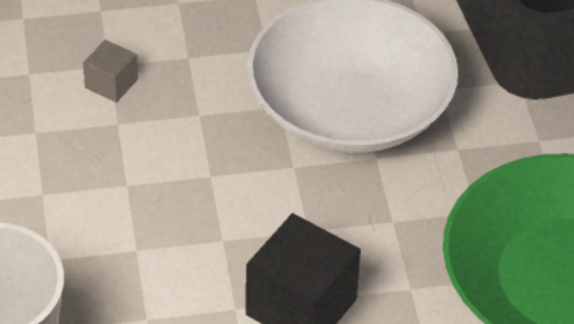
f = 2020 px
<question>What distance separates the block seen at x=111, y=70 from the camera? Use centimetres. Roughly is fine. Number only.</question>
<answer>116</answer>
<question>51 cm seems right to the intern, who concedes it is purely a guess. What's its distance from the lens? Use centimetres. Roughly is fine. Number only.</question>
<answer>116</answer>
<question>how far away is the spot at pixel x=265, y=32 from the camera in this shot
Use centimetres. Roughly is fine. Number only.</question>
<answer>116</answer>
